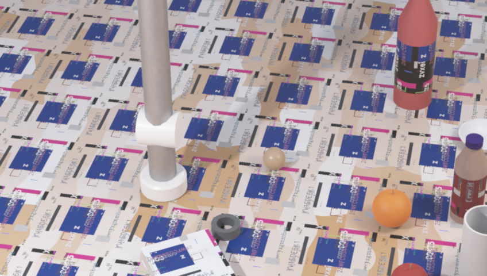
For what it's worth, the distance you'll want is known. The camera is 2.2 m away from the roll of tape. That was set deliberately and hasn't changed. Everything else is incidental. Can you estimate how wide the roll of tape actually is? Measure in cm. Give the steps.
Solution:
Distance ≈ 220.0 cm (your figure)
Edge pixels: (211, 227), (239, 227)
Size in the image = 239 - 211 = 28 px
Focal length ≈ 1240 px
Actual size = distance × size in the image / focal length = 220.0 × 28 / 1240 = 5.0 cm
